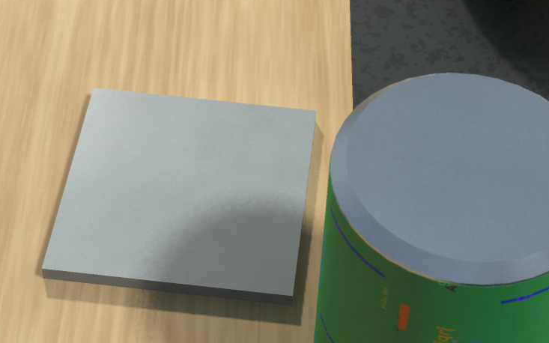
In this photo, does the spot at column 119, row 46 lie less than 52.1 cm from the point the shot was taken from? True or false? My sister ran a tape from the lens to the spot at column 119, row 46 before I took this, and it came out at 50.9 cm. True
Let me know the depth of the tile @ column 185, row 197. 45.4 cm from the camera.
